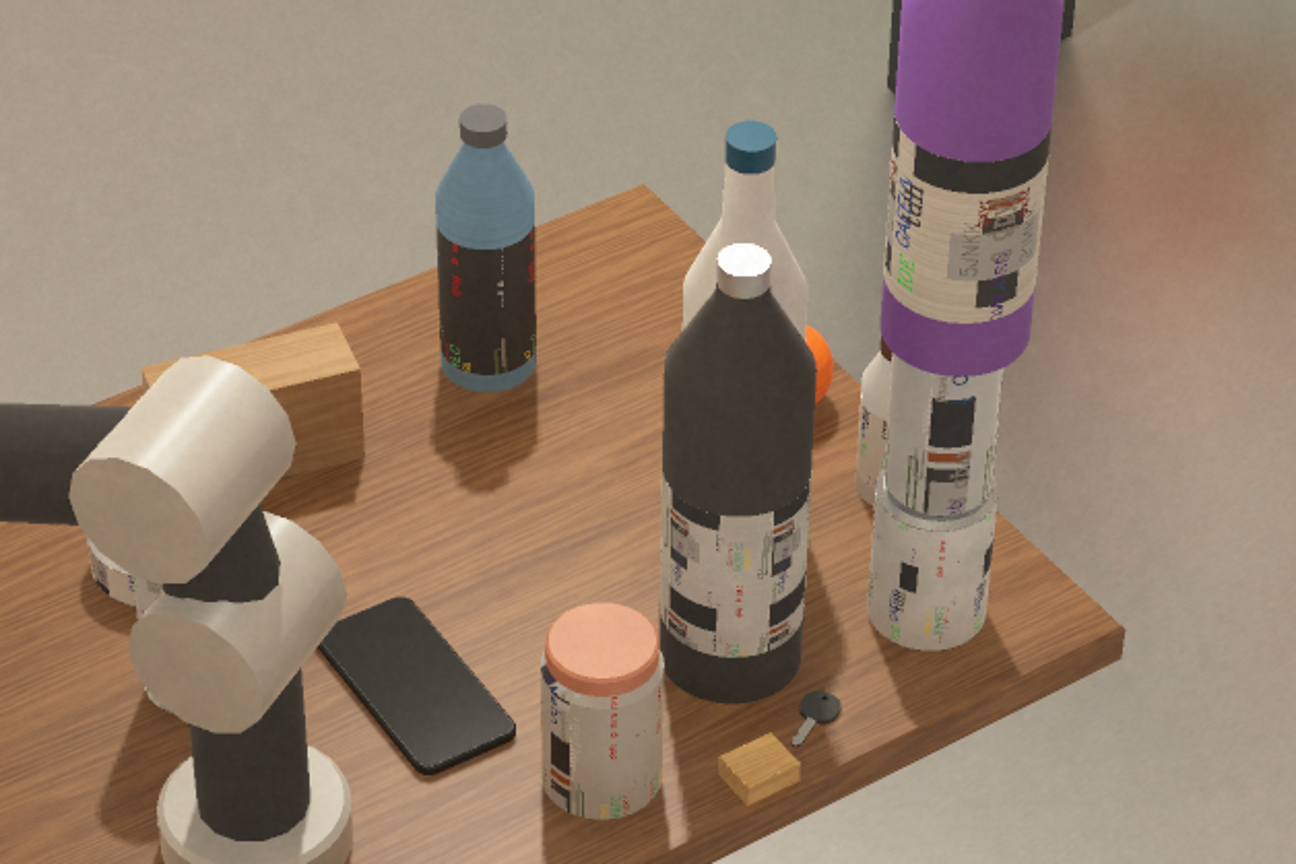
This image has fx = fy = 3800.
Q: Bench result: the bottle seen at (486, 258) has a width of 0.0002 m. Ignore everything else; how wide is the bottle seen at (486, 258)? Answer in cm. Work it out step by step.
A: 0.0002 m can't be right, so I'll go by the picture.
Depth ~ 245.1 cm
Opposite edges: (438, 248), (533, 246)
Span in pixels = sqrt((533 - 438)**2 + (248 - 246)**2) = 95 px
Actual span = depth * span in pixels / focal length = 245.1 * 95 / 3800 = 6.1 cm
